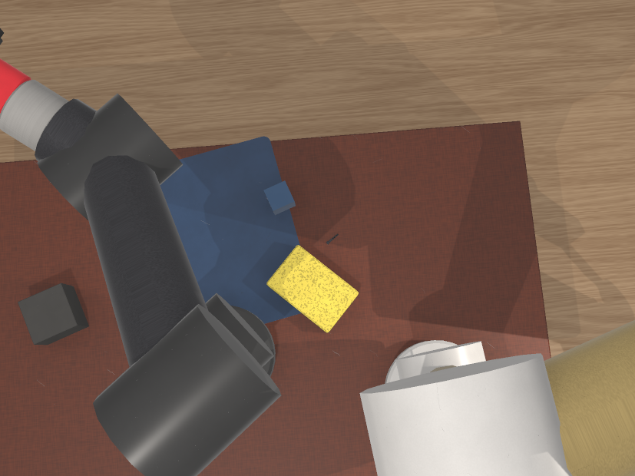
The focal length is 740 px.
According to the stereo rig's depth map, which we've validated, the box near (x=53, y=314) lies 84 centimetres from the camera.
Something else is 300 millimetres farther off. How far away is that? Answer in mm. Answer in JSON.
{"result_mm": 1140}
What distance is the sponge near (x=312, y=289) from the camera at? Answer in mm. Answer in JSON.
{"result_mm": 856}
